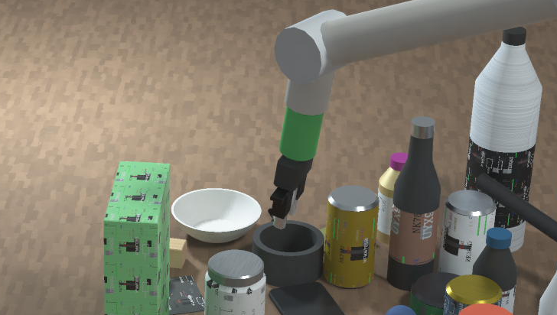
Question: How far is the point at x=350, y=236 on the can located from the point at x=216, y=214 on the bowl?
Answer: 0.26 m

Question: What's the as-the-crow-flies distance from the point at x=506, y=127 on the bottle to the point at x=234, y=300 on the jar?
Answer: 0.45 m

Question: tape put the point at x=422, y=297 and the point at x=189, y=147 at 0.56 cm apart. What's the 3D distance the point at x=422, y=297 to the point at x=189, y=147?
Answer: It looks closer to 0.56 m, so I'd double-check that 0.56 cm.

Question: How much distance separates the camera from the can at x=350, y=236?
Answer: 2.11 m

